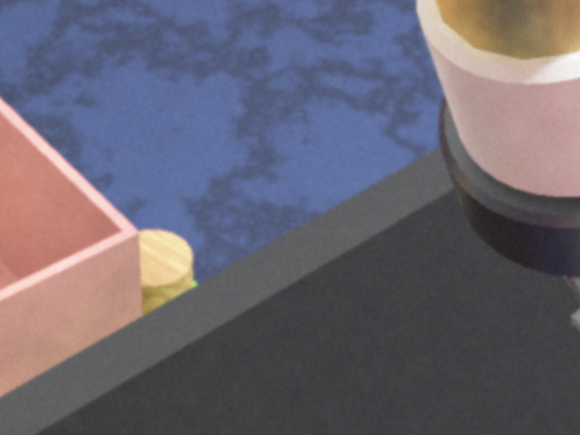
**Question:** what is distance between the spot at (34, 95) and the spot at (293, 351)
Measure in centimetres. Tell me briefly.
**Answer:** Roughly 204.7 centimeters in a straight line.

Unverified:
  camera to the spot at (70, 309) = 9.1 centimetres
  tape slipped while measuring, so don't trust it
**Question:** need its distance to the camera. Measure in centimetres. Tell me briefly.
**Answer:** It's about 98.4 centimeters away.

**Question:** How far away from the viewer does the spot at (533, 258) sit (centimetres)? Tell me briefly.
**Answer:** About 52.4 centimeters from the camera.

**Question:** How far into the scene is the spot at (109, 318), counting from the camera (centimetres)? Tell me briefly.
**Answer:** The spot at (109, 318) sits about 100.6 centimeters away.

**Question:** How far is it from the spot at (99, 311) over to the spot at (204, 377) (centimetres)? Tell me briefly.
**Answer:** The distance is about 31.3 centimeters.

